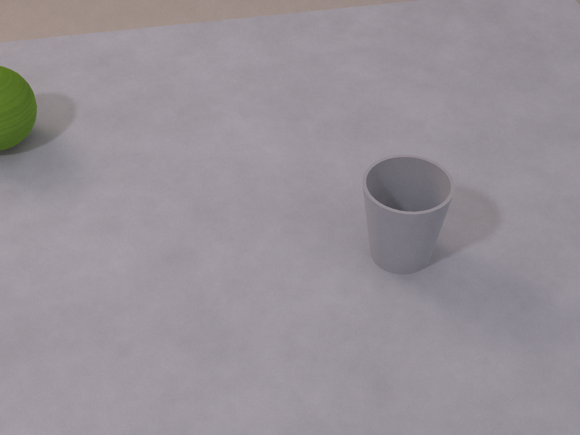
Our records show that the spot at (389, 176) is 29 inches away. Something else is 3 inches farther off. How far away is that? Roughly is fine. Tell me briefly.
That comes to 32 inches.
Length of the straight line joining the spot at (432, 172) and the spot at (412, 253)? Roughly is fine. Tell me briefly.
Straight line: 3 inches.
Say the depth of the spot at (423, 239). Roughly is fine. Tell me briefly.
Depth: 28 inches.
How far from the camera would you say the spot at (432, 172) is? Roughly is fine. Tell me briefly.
29 inches from the camera.
